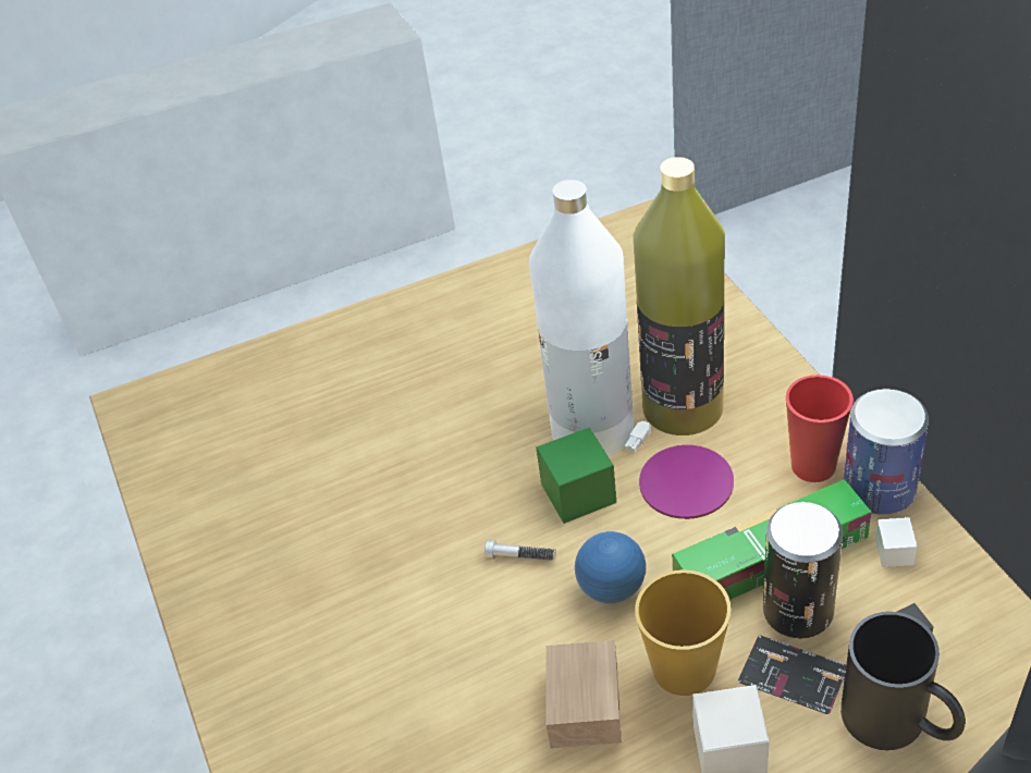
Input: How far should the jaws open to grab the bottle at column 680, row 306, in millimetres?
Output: 86 millimetres
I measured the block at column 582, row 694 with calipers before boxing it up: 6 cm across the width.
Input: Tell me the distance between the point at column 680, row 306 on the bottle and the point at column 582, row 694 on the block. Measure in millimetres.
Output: 374 millimetres
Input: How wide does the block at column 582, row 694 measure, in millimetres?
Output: 60 millimetres
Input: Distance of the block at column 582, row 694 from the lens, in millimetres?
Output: 1069 millimetres
